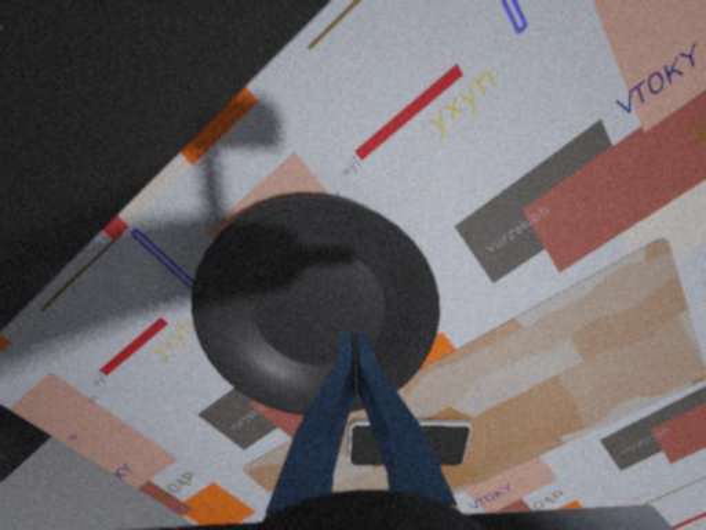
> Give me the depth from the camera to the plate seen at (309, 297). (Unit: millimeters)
278
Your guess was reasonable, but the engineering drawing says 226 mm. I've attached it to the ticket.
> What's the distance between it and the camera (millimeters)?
226
